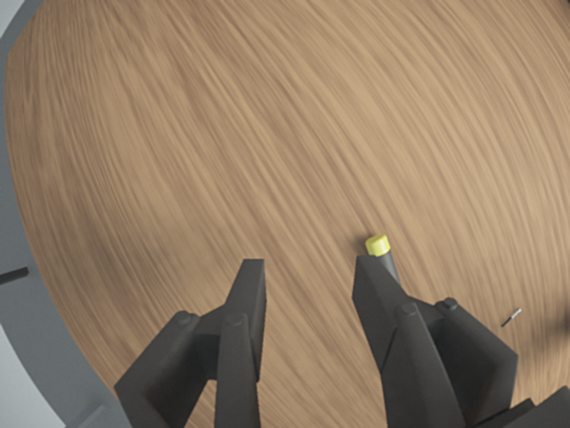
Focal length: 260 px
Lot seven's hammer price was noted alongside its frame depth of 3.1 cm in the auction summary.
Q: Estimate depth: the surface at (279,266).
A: 19.3 cm
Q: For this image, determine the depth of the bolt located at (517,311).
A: 16.2 cm
